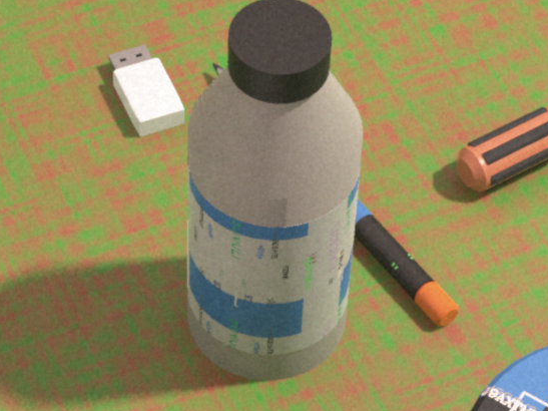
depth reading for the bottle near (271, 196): 0.698 metres
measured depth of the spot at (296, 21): 0.684 metres
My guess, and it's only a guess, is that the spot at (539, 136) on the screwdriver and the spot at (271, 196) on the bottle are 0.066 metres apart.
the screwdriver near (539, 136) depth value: 0.82 metres
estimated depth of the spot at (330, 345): 0.777 metres
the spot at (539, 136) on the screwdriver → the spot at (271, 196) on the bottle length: 0.155 metres
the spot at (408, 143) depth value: 0.839 metres
